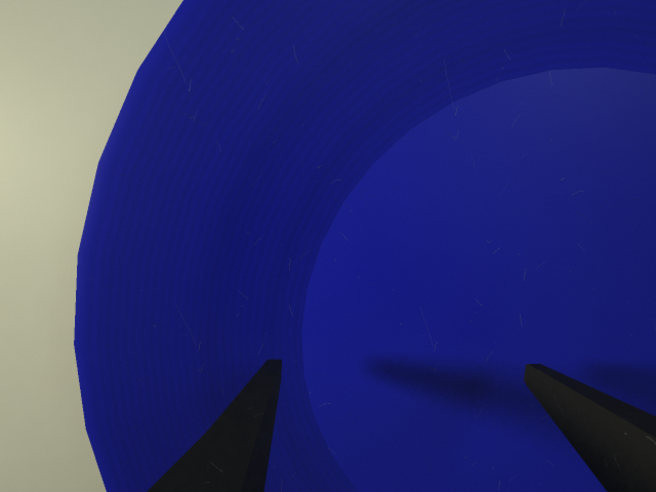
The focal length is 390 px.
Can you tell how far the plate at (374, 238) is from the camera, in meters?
Around 0.111 m.
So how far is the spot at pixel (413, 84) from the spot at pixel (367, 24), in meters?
Around 0.019 m.
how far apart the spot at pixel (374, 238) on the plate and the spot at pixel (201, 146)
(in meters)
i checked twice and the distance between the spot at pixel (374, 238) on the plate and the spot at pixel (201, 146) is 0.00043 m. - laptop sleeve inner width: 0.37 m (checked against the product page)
I think there's been a mix-up: it looks like 0.052 m, not 0.00043 m.
